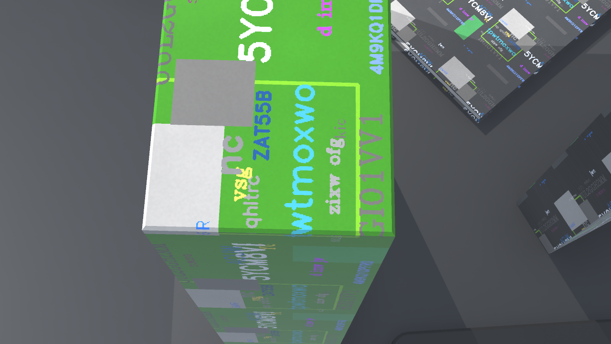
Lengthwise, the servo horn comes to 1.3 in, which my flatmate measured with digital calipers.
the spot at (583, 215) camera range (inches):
15.6
